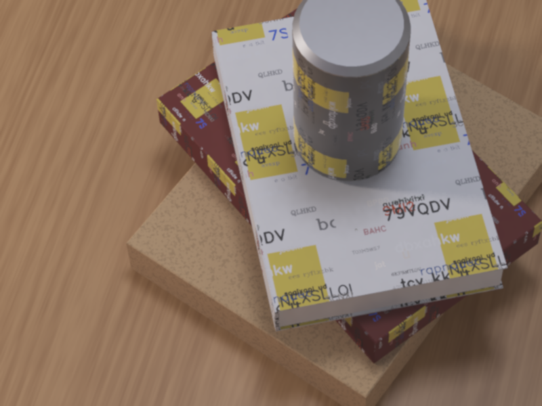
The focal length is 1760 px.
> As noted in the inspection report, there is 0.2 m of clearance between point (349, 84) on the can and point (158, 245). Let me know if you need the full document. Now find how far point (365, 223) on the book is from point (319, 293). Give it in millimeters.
53 millimeters
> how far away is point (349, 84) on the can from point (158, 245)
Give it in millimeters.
200 millimeters
